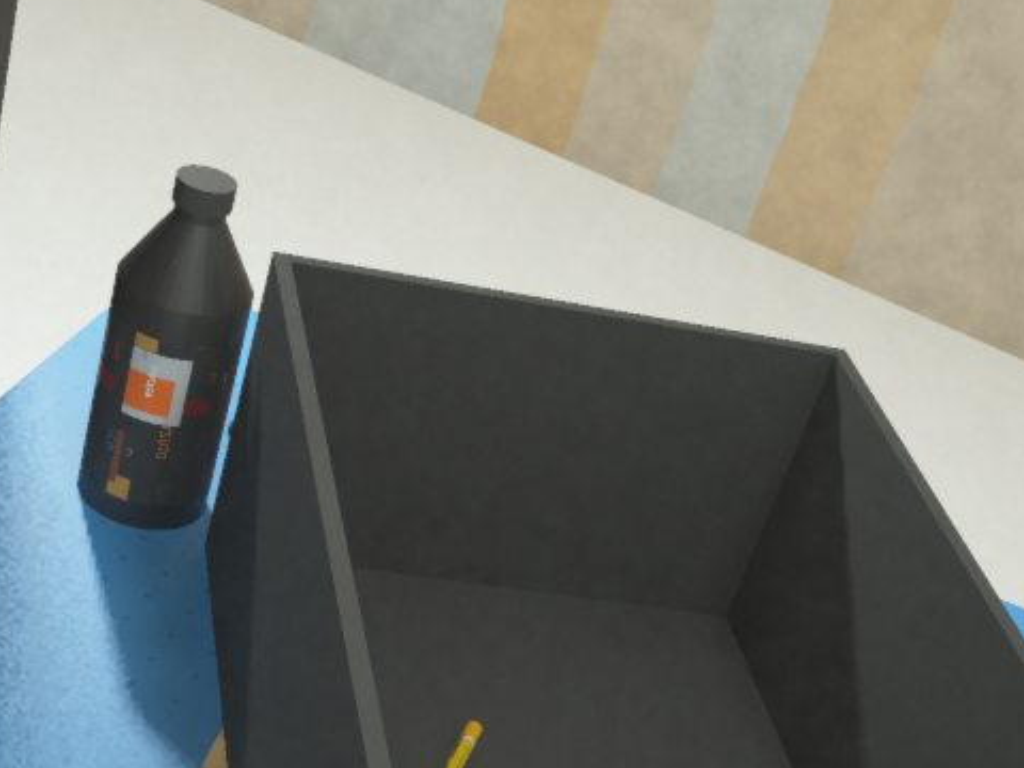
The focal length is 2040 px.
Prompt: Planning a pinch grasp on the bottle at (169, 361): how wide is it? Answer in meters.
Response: 0.066

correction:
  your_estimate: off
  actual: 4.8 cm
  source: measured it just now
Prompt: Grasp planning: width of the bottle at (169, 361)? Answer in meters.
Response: 0.048

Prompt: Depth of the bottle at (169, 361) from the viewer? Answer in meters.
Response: 0.73

